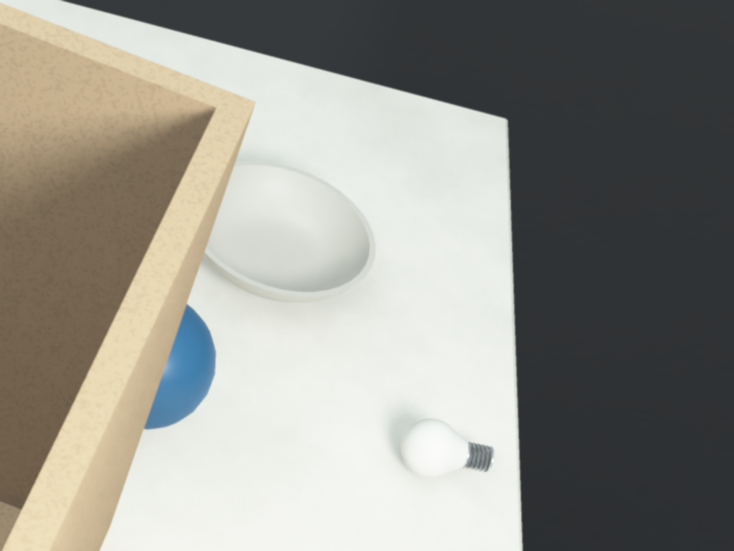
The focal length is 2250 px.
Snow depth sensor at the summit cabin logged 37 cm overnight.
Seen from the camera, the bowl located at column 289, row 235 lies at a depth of 105.1 cm.
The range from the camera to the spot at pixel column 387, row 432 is 98 cm.
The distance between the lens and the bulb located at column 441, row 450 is 95.1 cm.
